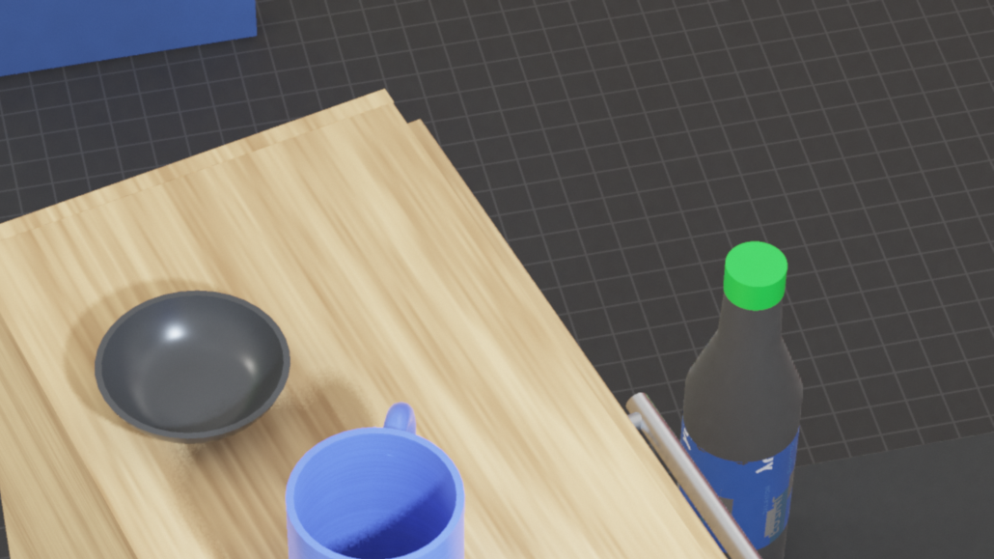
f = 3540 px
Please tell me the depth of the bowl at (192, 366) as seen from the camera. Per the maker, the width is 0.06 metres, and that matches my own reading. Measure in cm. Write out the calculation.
Physical span ≈ 6.0 cm (given)
Opposite edges: (95, 367), (289, 367)
Apparent span = 289 - 95 = 194 px
Distance from the camera = focal length · physical span / apparent span = 3540 · 6.0 / 194 = 109.5 cm
